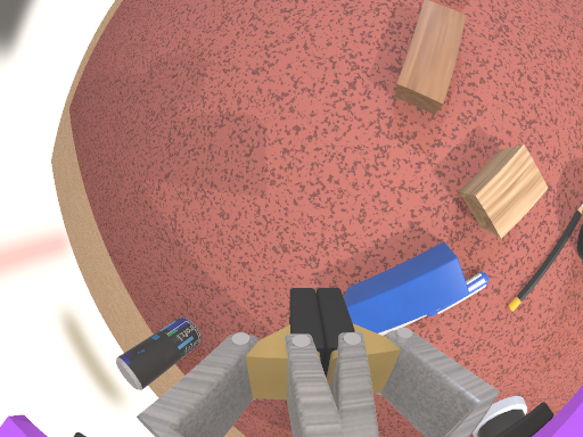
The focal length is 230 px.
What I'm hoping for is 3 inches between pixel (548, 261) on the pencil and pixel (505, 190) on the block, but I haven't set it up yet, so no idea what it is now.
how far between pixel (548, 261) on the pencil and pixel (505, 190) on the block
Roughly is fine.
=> around 5 inches
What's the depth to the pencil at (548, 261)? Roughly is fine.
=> around 5 inches
